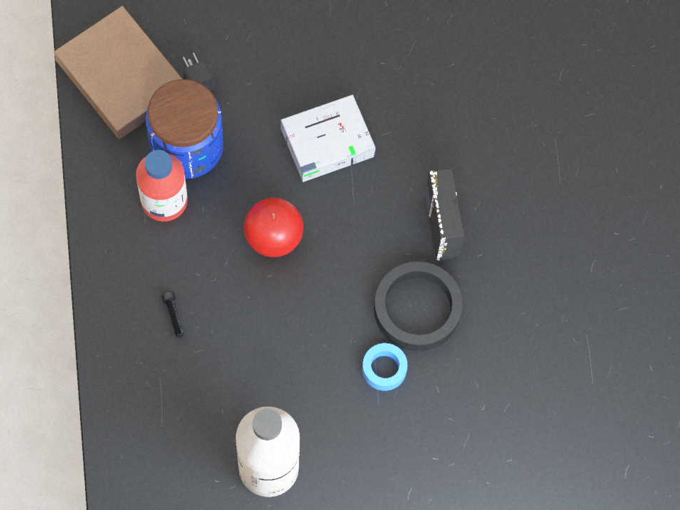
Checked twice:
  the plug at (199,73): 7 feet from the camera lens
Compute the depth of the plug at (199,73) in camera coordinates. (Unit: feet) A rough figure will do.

7 feet

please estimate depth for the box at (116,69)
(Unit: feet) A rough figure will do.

7 feet

